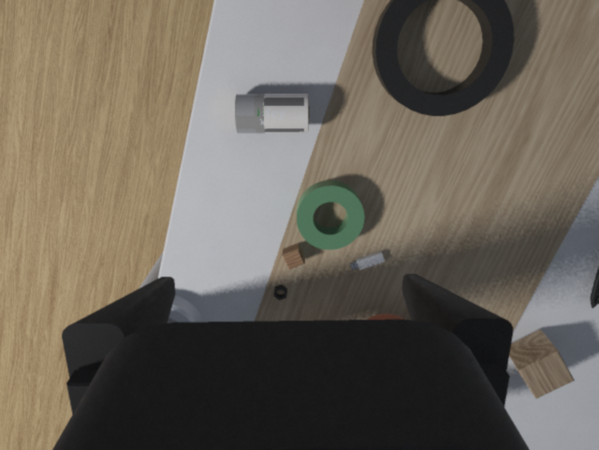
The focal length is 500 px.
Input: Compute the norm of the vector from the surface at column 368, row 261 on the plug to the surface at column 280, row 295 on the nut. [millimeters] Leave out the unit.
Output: 95
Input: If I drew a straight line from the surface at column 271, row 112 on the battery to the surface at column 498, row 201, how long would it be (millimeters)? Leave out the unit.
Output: 229
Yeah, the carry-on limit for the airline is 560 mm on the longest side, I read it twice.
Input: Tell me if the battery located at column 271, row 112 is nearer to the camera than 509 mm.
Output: Yes
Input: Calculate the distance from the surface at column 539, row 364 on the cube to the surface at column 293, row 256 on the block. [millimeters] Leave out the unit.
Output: 261
